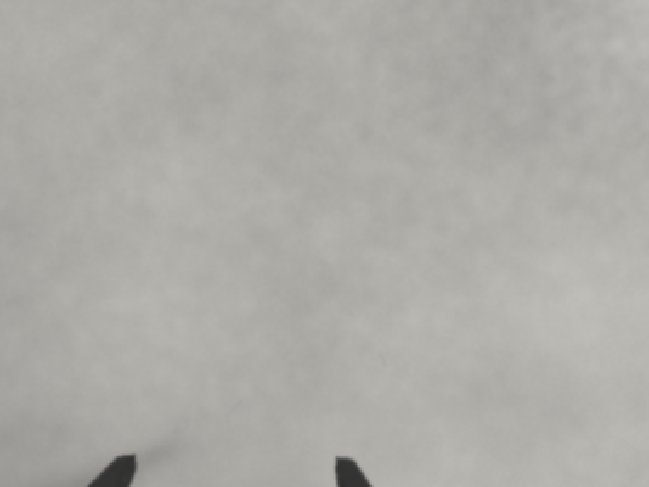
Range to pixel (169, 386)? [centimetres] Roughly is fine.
~17 centimetres
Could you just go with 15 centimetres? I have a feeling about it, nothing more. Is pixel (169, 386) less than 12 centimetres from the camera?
No
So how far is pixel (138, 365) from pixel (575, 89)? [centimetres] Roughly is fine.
~14 centimetres
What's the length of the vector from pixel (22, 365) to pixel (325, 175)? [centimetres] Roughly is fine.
~10 centimetres
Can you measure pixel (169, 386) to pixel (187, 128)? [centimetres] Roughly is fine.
~7 centimetres
